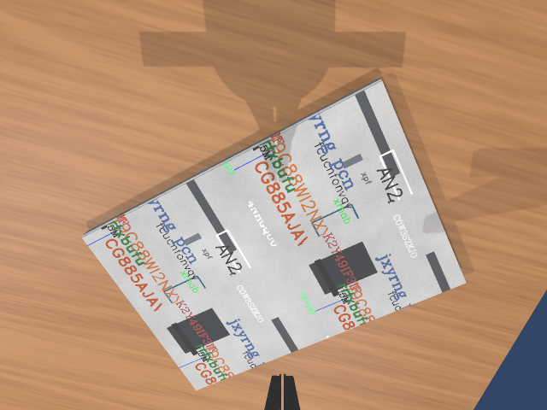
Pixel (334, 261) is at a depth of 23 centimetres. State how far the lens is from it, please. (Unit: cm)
23 centimetres
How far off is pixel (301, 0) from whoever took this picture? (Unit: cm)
19.2 centimetres
